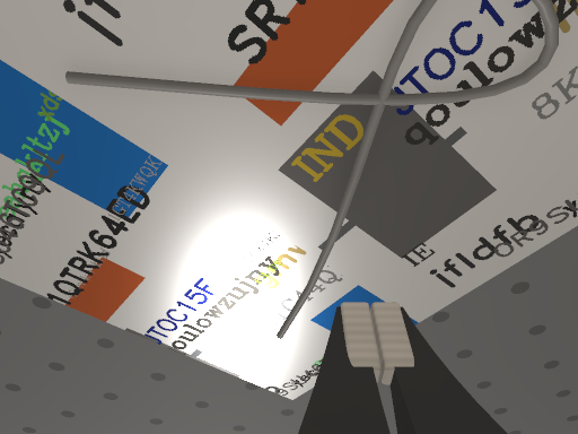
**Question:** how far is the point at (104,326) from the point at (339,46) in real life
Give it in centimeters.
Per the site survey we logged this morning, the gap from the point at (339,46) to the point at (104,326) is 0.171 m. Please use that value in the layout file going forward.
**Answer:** It comes to 17.1 centimeters.

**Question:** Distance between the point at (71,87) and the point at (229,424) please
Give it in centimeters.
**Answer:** Straight line: 22.9 centimeters.

